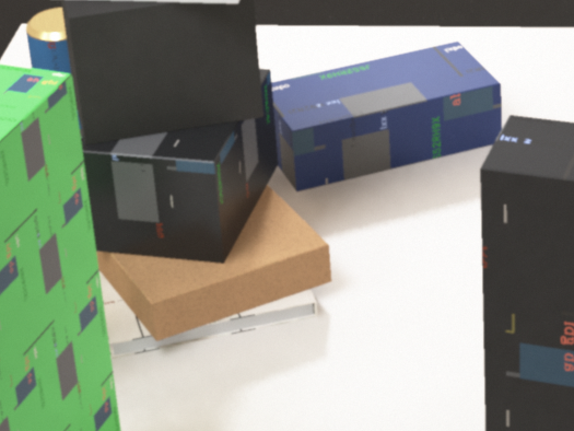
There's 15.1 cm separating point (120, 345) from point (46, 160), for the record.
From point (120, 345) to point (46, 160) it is 15.1 cm.
